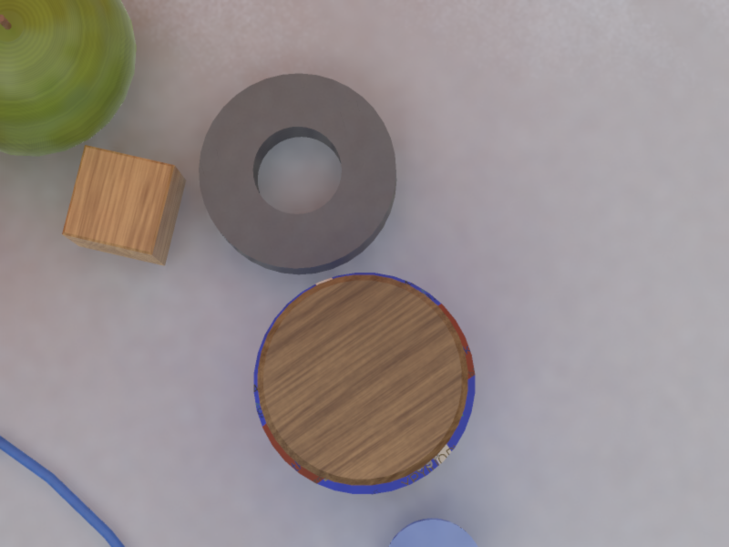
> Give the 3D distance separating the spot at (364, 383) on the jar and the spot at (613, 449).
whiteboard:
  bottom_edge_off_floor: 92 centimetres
around 13.6 centimetres
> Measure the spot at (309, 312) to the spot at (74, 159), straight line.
around 15.5 centimetres
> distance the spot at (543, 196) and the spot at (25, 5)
around 19.8 centimetres
